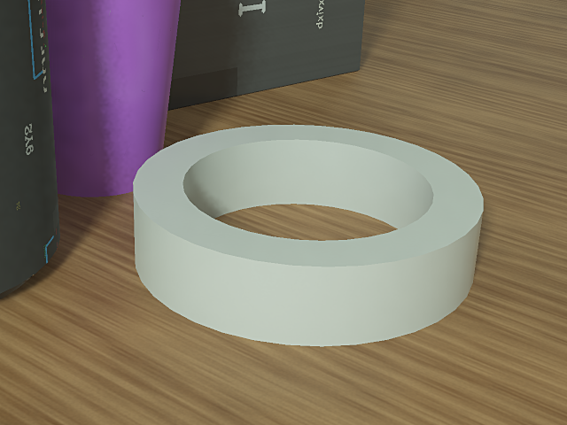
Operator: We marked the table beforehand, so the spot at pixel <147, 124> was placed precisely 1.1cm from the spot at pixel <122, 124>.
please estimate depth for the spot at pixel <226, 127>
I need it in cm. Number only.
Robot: 42.3
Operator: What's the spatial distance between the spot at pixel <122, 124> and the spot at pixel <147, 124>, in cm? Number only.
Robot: 1.1
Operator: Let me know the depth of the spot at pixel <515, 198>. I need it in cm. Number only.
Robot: 36.7
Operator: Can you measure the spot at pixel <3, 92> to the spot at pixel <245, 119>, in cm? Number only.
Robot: 18.8
